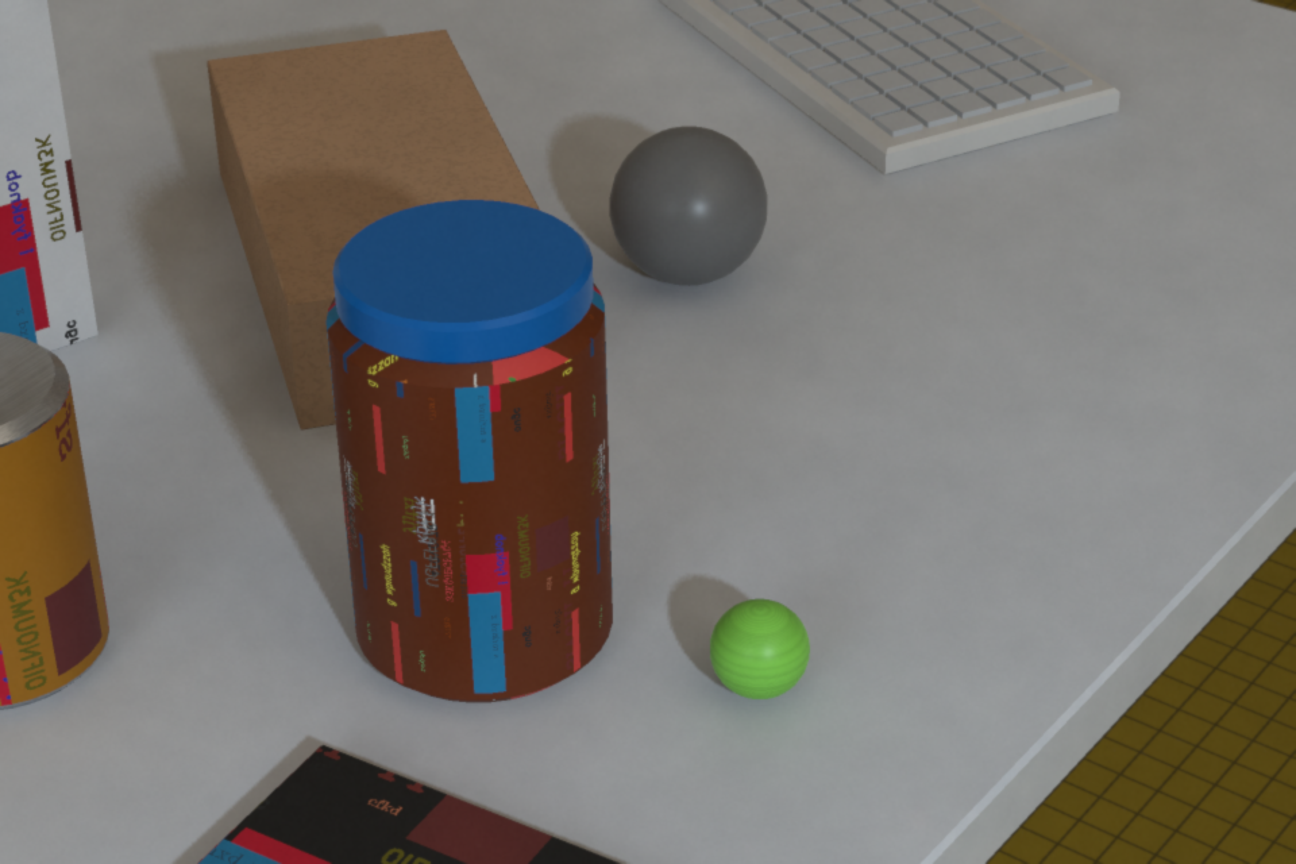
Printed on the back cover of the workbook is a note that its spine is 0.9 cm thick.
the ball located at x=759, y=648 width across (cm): 3.3
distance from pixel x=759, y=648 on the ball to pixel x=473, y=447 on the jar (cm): 12.1
